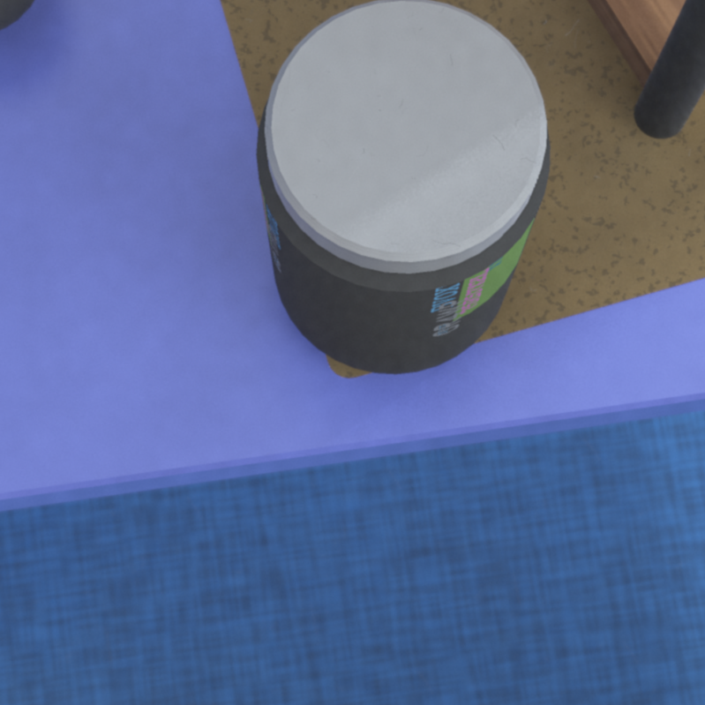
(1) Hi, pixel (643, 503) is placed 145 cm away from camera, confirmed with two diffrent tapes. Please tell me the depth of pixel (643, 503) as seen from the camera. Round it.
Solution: Depth: 145 cm.
